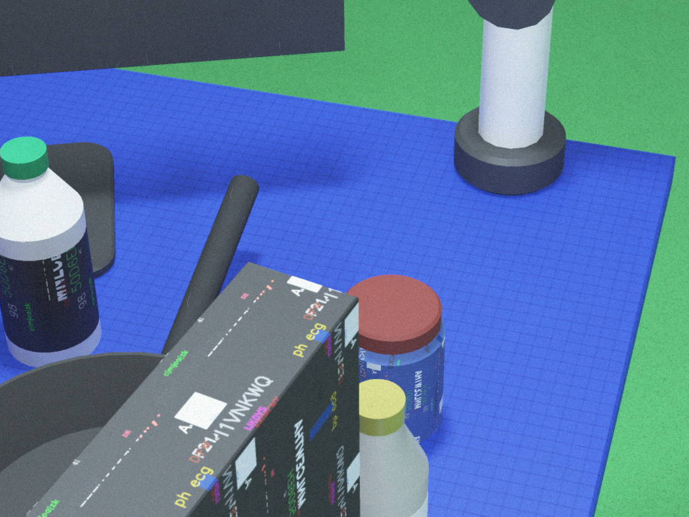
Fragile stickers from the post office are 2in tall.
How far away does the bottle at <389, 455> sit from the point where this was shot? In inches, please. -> 33.8in.
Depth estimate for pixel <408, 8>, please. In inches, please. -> 108in.
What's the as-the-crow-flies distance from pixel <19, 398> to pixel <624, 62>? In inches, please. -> 68.5in.
